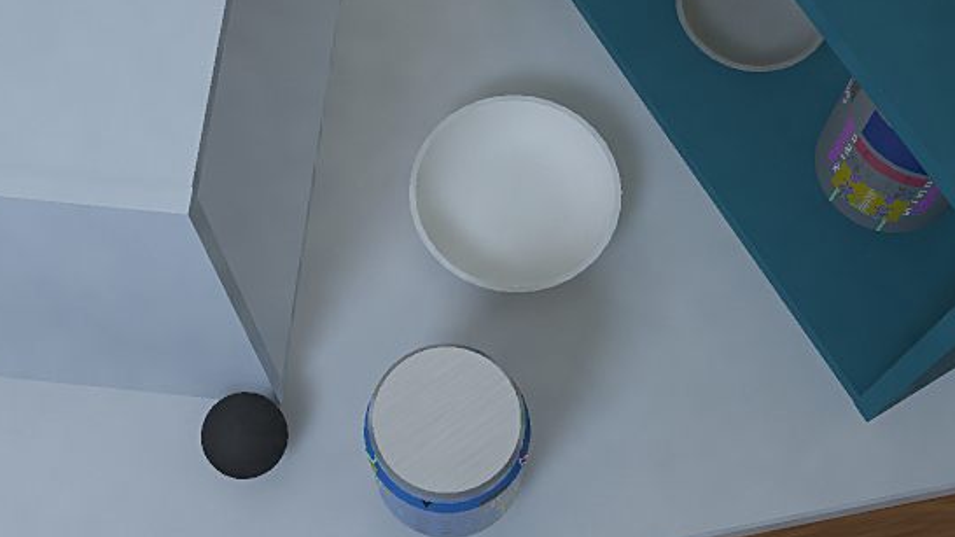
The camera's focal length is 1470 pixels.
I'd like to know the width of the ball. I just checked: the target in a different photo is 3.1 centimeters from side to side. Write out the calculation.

Distance from the camera ≈ 66.5 cm
Edge pixels: (202, 435), (287, 435)
Size in pixels = 287 - 202 = 85 px
Actual size = distance from the camera × size in pixels / focal length = 66.5 × 85 / 1470 = 3.8 cm
